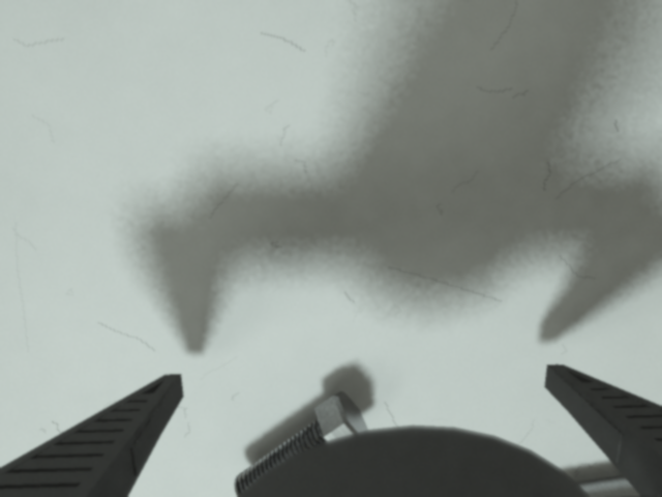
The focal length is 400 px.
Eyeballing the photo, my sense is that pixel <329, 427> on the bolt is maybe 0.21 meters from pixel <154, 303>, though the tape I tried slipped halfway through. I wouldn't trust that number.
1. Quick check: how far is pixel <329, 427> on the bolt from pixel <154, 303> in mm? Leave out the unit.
62
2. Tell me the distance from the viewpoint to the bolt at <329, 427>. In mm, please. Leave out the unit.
112
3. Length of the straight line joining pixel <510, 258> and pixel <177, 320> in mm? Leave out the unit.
100
